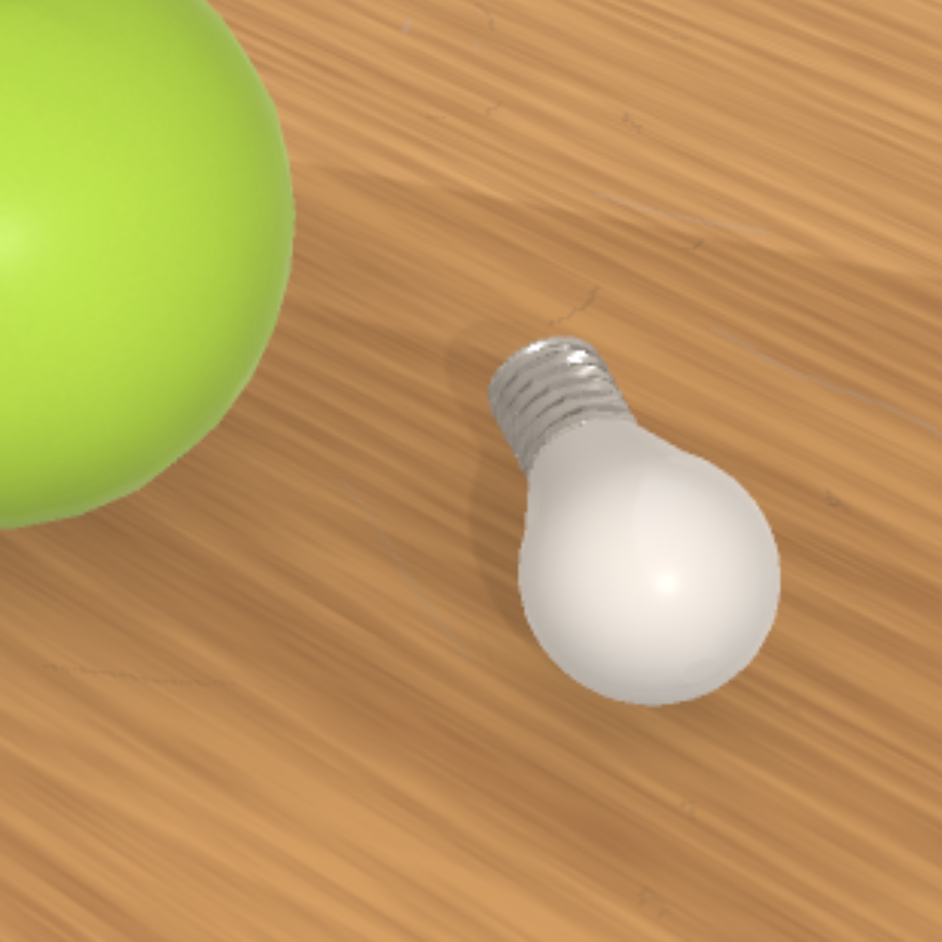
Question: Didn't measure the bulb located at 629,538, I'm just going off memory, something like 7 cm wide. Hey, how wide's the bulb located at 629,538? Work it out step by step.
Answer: Depth ≈ 28.5 cm
Endpoints: (525, 614), (684, 455)
Span in the image = √((684 - 525)² + (614 - 455)²) = 225 px
Focal length ≈ 2760 px
Real span = depth × span in the image / focal length = 28.5 × 225 / 2760 = 2.3 cm
